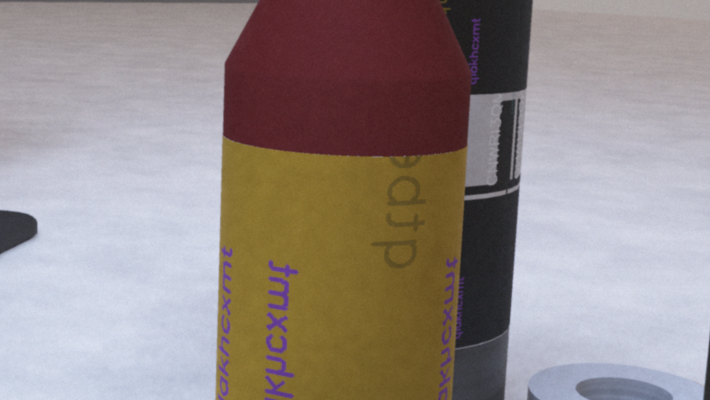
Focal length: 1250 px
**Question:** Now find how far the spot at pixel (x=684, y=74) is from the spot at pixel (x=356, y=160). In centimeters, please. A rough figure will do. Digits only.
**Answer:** 190

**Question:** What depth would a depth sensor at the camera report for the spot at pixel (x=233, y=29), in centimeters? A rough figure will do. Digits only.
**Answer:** 288

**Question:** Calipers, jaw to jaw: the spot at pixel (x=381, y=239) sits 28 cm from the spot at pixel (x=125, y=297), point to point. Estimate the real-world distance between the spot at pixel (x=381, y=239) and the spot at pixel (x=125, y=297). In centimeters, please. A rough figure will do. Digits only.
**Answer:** 28

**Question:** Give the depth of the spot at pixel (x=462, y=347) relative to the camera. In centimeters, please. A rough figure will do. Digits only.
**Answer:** 36

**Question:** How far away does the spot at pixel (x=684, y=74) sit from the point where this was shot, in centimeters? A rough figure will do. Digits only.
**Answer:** 196

